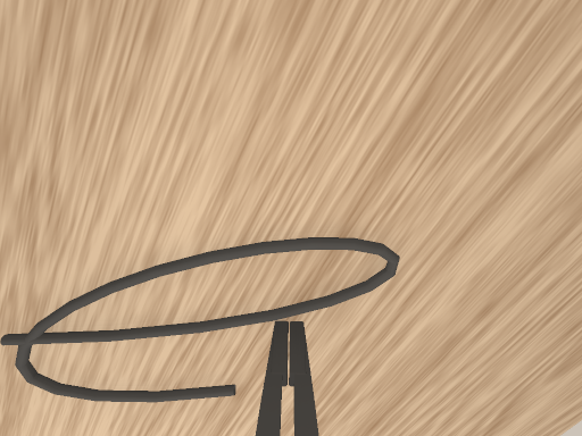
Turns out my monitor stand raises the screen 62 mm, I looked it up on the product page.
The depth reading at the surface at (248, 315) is 164 mm.
